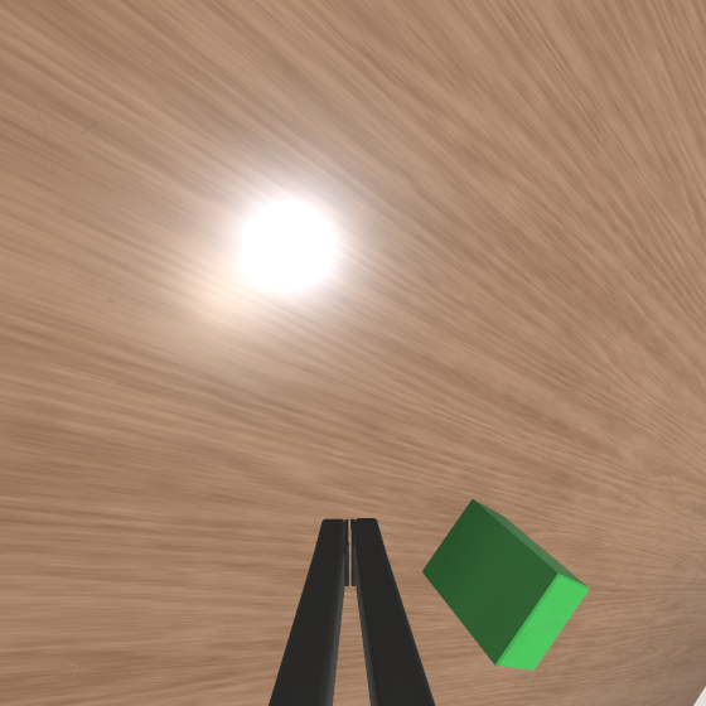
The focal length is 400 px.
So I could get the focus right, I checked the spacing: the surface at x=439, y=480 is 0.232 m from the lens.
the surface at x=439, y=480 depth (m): 0.232
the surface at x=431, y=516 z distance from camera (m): 0.239
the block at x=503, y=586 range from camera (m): 0.213
